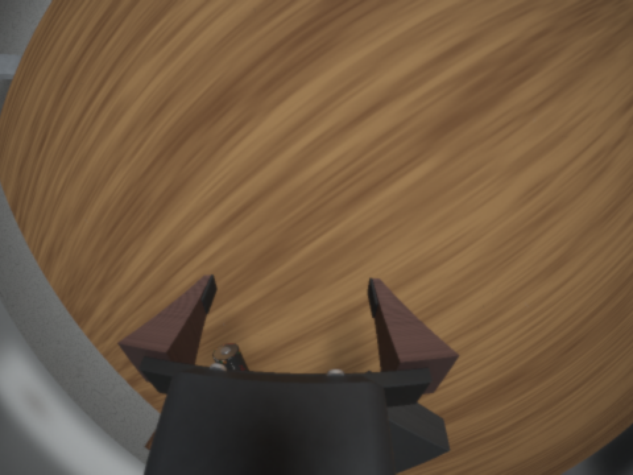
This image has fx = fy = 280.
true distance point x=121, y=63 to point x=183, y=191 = 10.9 centimeters.
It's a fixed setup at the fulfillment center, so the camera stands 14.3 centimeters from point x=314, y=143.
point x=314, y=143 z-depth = 14.3 centimeters.
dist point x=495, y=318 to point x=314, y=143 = 16.4 centimeters.
